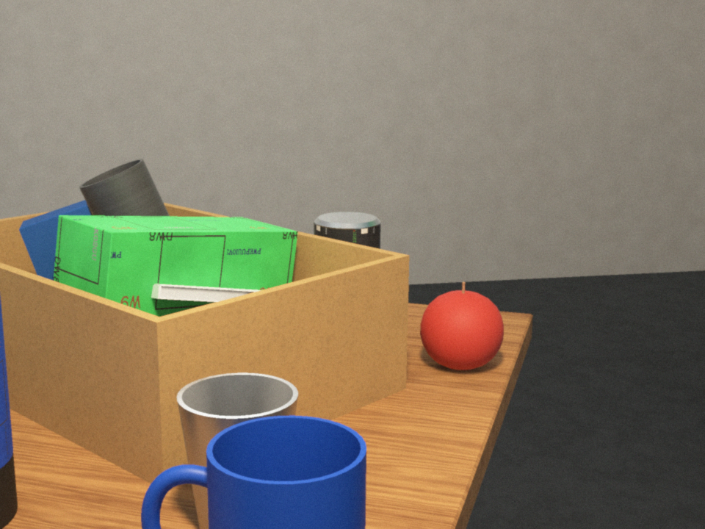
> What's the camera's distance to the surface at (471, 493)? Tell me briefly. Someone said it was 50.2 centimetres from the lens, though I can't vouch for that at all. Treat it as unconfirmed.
Roughly 68.6 centimetres.
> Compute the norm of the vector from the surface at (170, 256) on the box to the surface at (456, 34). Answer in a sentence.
They're about 276.3 centimetres apart.
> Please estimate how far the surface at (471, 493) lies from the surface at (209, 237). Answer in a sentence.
They're about 29.7 centimetres apart.
